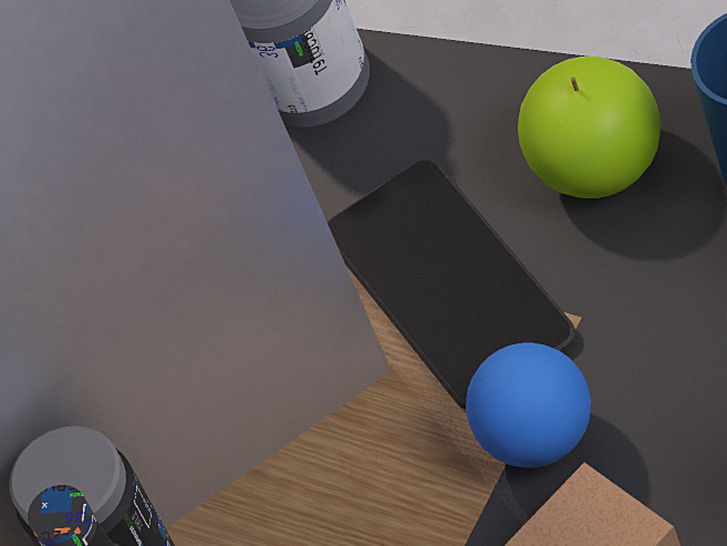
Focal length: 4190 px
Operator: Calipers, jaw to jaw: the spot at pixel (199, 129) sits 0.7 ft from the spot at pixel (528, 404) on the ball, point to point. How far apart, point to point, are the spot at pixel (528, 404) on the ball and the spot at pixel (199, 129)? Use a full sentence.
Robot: The straight-line distance between the spot at pixel (528, 404) on the ball and the spot at pixel (199, 129) is 0.7 ft.
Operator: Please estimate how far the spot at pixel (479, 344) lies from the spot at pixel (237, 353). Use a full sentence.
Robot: In the real scene, the spot at pixel (479, 344) and the spot at pixel (237, 353) are separated by 0.4 ft, point to point.
